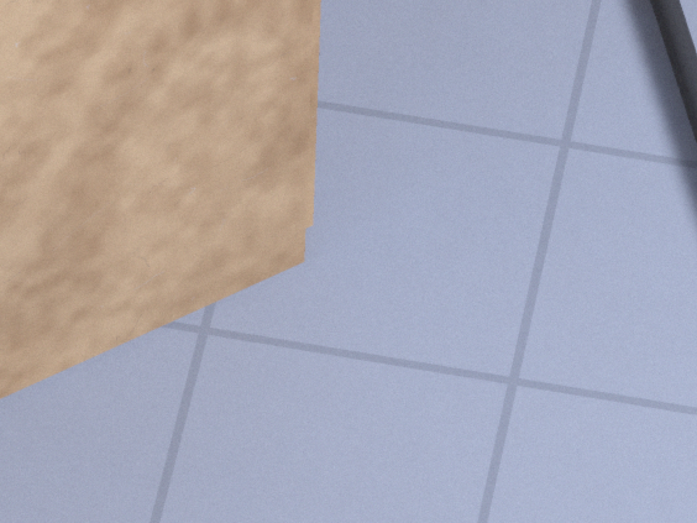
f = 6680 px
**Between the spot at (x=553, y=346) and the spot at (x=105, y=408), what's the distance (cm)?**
5 centimeters

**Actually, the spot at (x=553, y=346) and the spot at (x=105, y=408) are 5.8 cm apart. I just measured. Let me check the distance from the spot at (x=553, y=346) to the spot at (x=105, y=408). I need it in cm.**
5.8 centimeters

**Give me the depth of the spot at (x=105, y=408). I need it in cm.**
84.6 centimeters

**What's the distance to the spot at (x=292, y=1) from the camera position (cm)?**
82 centimeters

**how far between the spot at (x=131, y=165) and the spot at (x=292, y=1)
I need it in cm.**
2.9 centimeters

